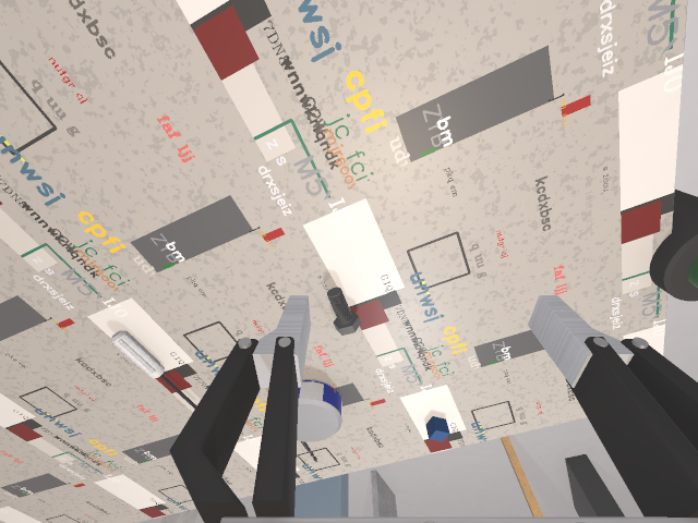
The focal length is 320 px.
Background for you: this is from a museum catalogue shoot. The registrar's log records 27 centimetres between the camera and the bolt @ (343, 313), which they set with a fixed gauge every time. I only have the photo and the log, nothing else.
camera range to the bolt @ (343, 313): 27 centimetres.
